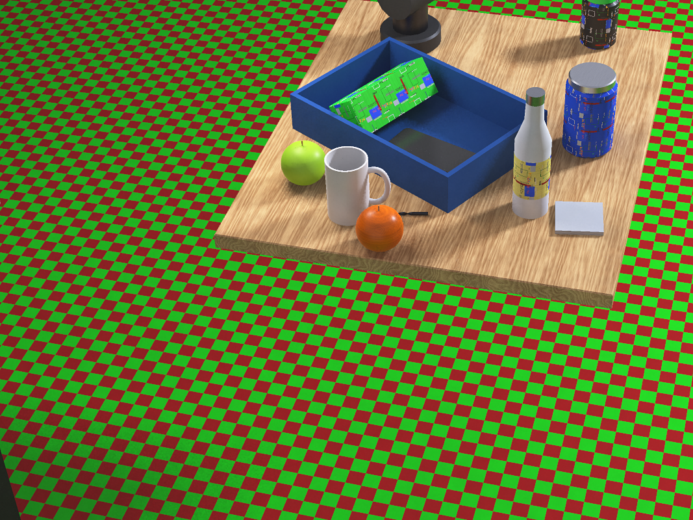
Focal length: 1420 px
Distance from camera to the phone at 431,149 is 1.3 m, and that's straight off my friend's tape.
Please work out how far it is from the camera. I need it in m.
1.3 m.
